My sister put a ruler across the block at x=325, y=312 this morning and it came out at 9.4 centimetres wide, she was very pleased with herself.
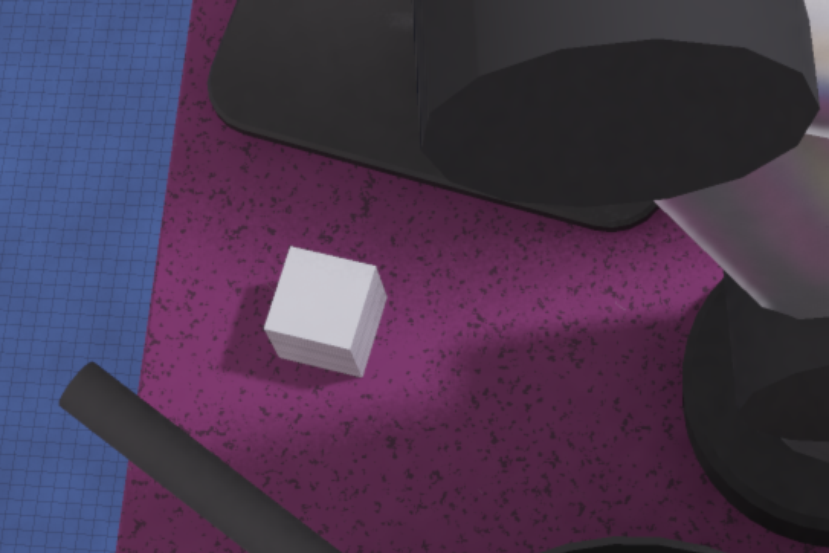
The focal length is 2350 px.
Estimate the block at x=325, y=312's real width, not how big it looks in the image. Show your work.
Real size = 9.4 cm (given)
So the width is 9.4 cm.
